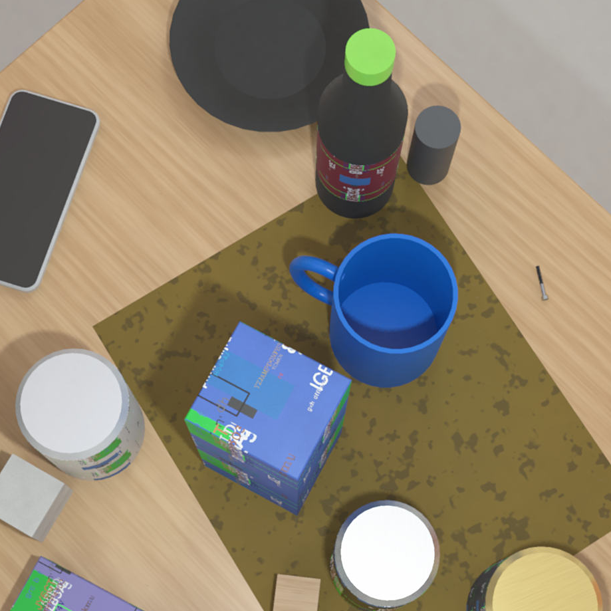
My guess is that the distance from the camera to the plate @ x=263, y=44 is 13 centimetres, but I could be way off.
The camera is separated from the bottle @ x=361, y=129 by 90 centimetres.
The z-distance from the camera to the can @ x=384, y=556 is 87 centimetres.
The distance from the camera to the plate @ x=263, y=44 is 108 centimetres.
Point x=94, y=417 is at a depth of 90 centimetres.
